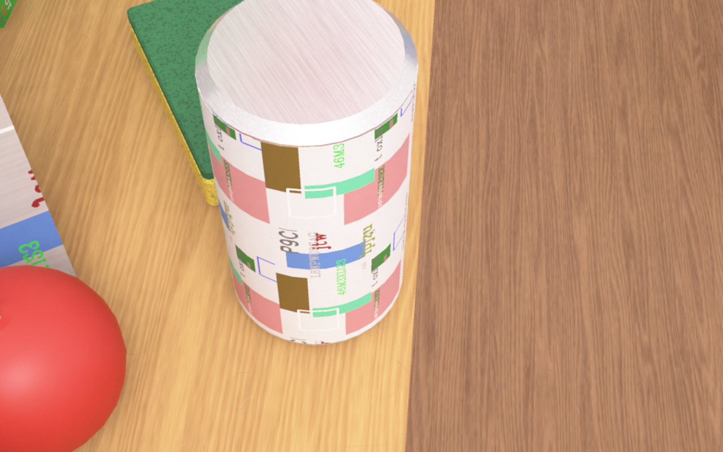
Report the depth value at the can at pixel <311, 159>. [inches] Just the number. 11.1
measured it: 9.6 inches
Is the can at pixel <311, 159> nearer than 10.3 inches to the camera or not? Yep
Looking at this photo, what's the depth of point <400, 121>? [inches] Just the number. 9.9
